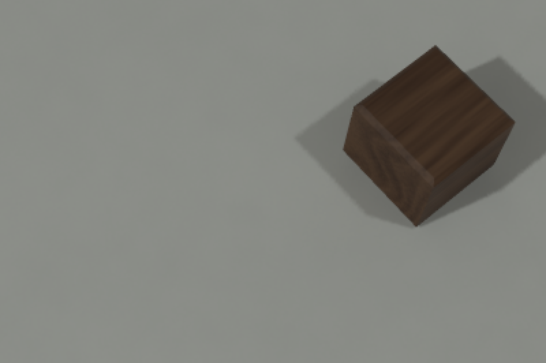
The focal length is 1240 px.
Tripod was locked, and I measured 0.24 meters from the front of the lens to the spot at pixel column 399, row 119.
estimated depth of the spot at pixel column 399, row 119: 0.24 meters
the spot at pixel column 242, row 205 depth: 0.25 meters
